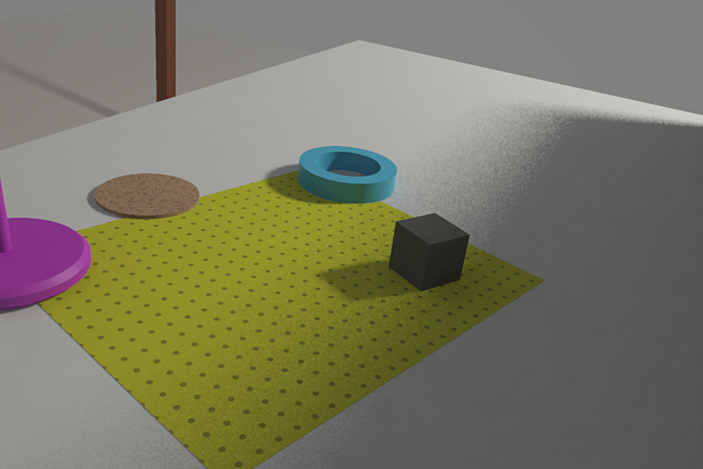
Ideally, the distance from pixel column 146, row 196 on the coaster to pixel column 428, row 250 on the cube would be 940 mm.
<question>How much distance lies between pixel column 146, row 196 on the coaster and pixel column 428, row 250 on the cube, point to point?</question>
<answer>304 mm</answer>
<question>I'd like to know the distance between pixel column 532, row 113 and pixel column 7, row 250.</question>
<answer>879 mm</answer>
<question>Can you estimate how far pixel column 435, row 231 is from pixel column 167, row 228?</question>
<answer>255 mm</answer>
